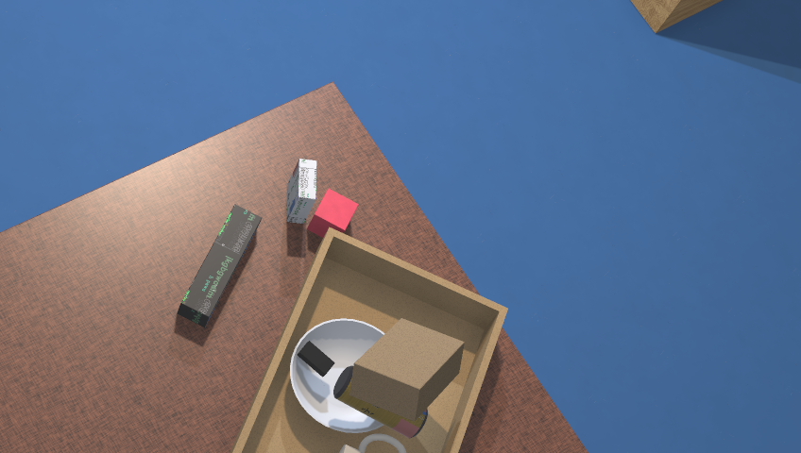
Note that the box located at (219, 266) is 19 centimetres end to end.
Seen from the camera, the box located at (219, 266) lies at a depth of 236 centimetres.
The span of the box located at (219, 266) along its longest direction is 19 centimetres.
